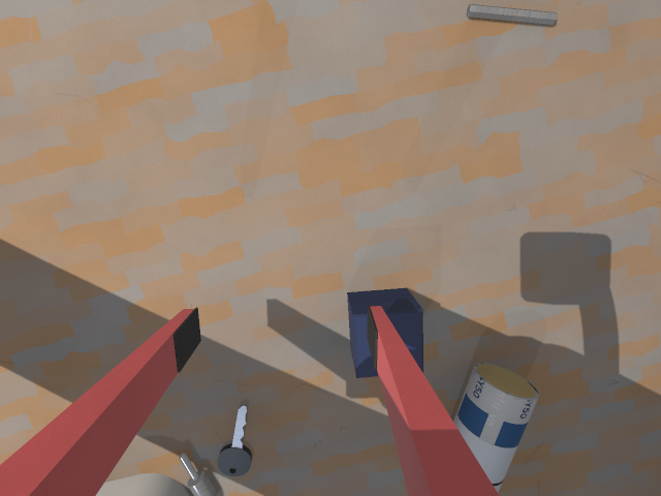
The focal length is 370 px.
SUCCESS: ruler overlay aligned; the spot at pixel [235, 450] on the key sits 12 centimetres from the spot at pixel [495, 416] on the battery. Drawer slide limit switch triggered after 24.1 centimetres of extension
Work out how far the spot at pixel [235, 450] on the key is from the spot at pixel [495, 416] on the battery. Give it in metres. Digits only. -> 0.12
